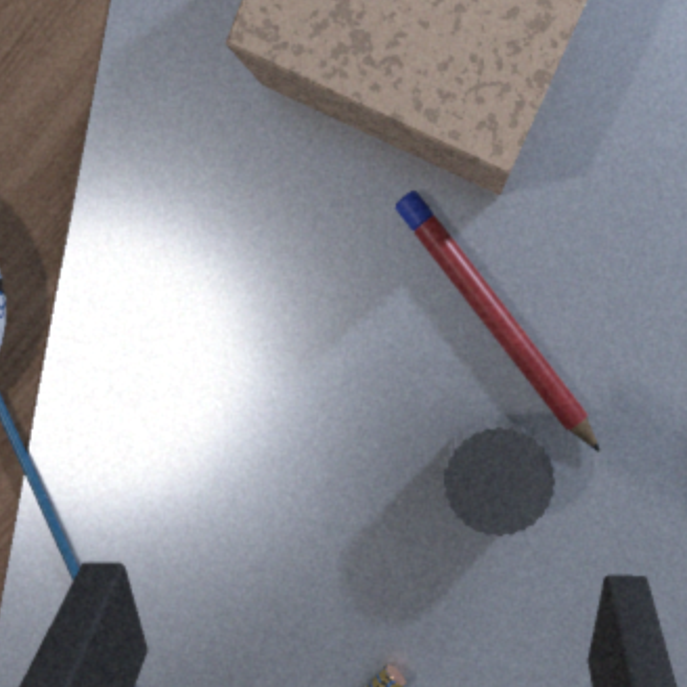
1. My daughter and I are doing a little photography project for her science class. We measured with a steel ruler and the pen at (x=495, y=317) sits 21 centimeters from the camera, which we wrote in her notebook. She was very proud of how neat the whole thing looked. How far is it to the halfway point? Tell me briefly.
That would be 10.5 centimeters.
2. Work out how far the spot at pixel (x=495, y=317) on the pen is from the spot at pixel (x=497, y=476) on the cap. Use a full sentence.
Taking depth into account, the spot at pixel (x=495, y=317) on the pen and the spot at pixel (x=497, y=476) on the cap are 4.1 centimeters apart.
